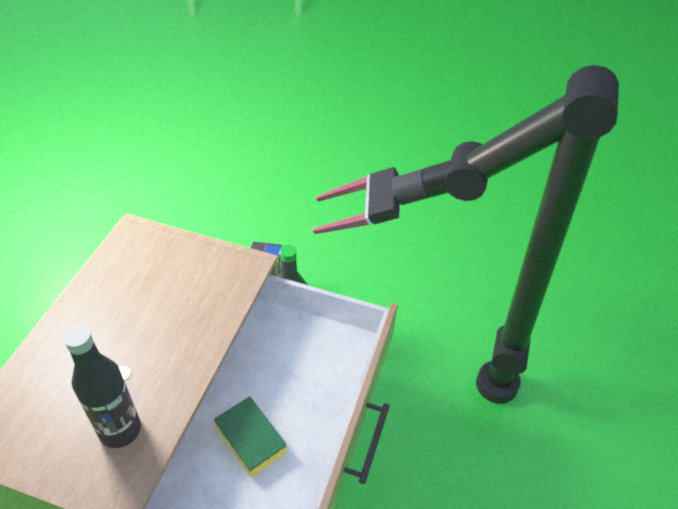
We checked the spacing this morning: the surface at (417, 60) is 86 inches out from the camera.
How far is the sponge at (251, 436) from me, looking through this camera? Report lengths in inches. 39 inches
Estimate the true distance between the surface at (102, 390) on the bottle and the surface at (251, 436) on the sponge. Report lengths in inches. 11 inches
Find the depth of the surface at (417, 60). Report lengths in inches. 86 inches
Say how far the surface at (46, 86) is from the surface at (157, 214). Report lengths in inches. 28 inches
